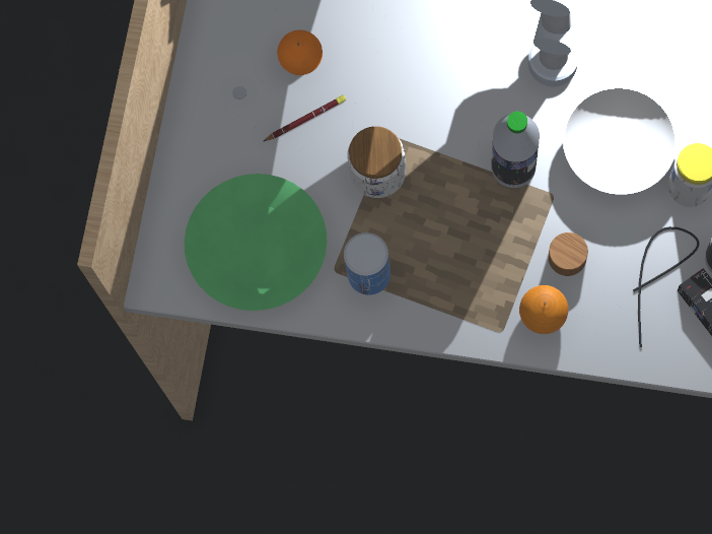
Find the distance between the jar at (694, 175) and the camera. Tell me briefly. Depth: 3 m.
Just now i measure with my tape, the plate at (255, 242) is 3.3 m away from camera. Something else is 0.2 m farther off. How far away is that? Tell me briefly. That would be 3.5 m.
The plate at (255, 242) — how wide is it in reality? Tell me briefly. 0.2 m
